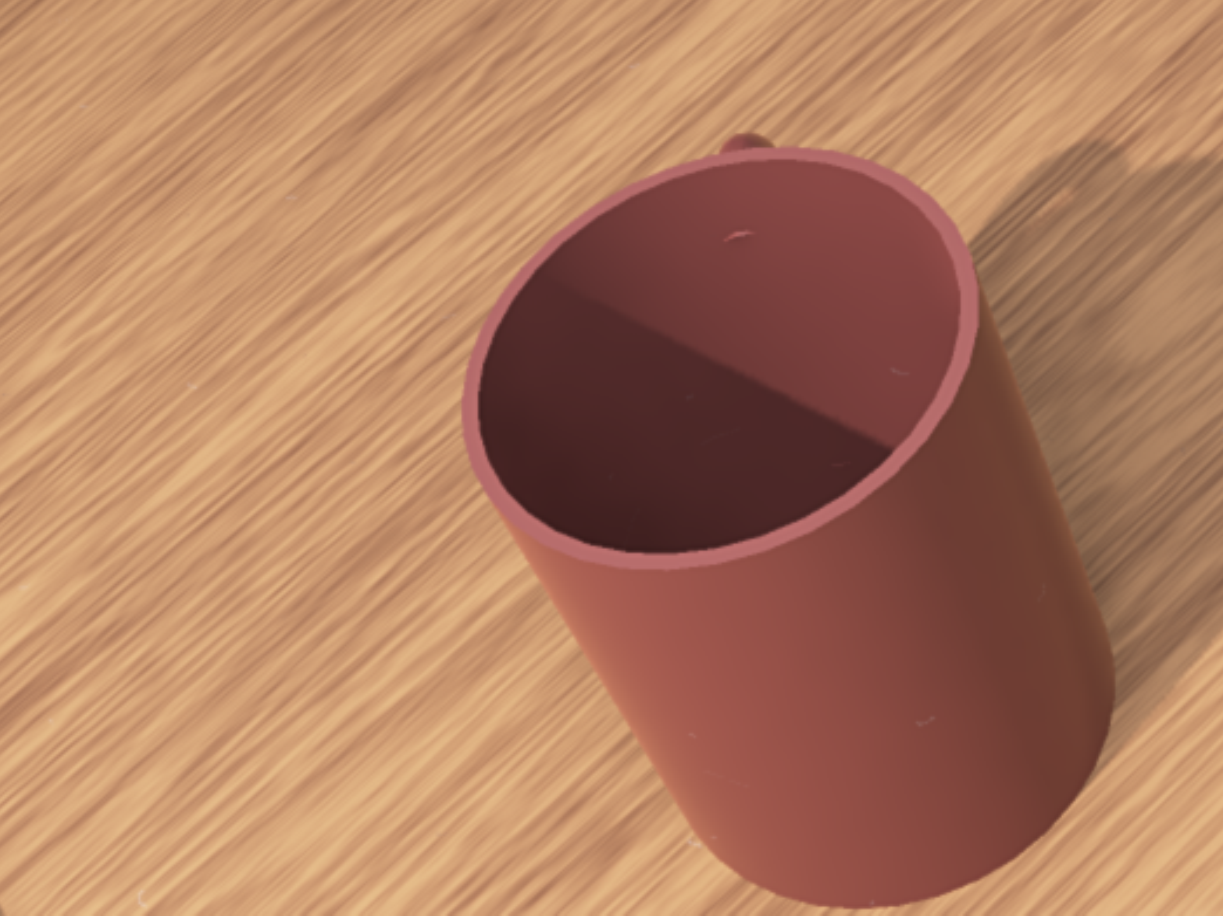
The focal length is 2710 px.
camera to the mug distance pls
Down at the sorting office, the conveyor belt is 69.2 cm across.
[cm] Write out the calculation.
Physical size ≈ 8.7 cm
Endpoints: (589, 661), (1023, 401)
Size in the image = √((1023 − 589)² + (661 − 401)²) = 506 px
Depth = focal length × physical size / size in the image = 2710 × 8.7 / 506 = 46.6 cm
